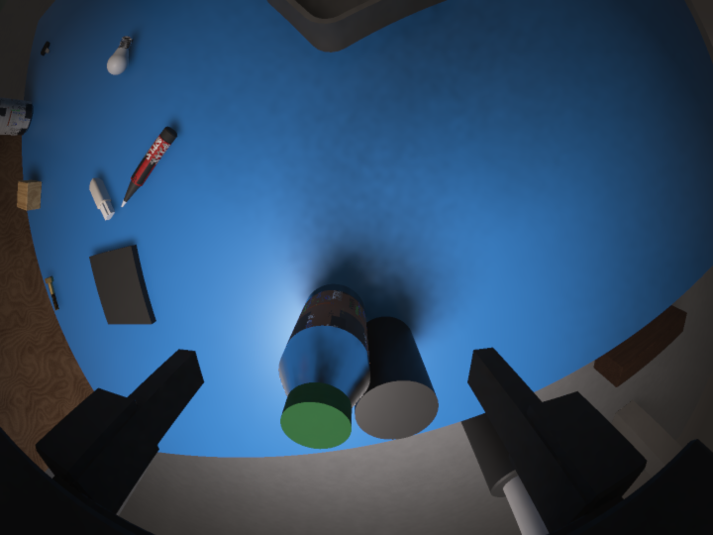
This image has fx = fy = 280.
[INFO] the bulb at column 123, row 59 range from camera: 14.4 centimeters
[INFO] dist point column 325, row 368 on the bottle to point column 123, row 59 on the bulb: 32.3 centimeters
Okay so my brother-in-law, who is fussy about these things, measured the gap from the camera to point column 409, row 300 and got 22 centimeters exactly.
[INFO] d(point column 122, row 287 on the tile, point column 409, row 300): 27.8 centimeters
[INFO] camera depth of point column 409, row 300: 22 centimeters
